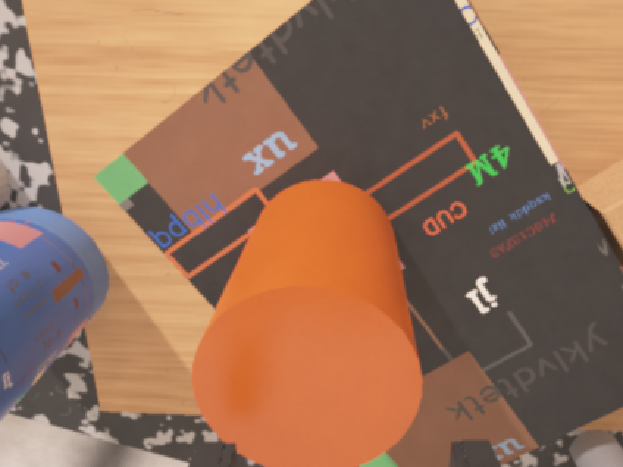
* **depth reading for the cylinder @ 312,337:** 5 in.
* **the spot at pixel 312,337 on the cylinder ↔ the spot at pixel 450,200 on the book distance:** 4 in.
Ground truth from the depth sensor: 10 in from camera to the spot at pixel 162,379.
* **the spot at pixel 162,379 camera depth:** 10 in.
